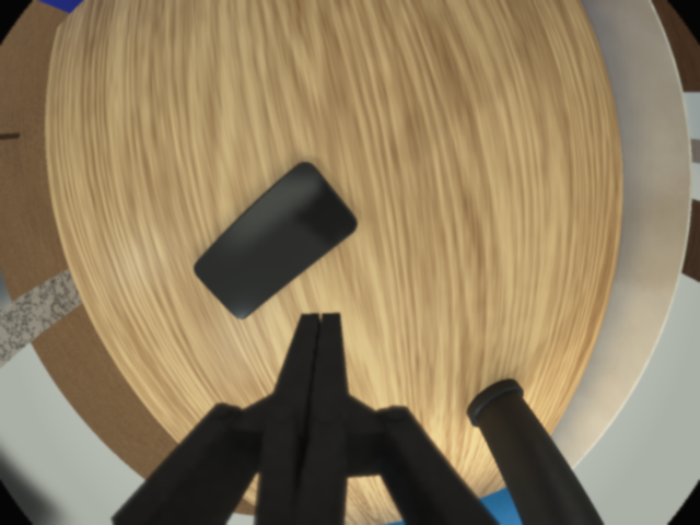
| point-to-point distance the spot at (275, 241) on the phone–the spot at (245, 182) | 2.2 in |
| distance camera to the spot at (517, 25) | 5.6 in |
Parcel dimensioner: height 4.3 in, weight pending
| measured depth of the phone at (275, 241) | 7.8 in |
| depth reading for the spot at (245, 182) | 7.4 in |
